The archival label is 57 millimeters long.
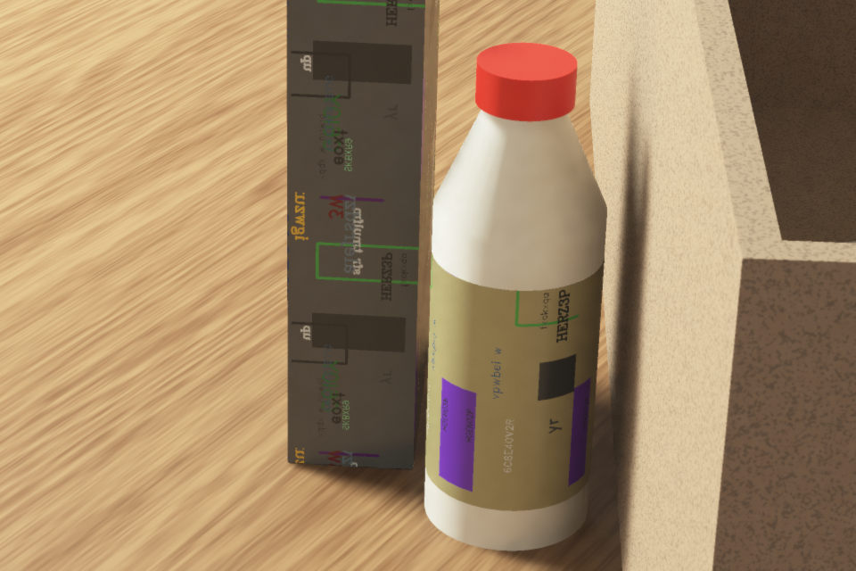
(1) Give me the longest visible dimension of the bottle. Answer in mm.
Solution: Approximately 161mm.
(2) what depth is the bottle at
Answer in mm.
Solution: Approximately 708mm.
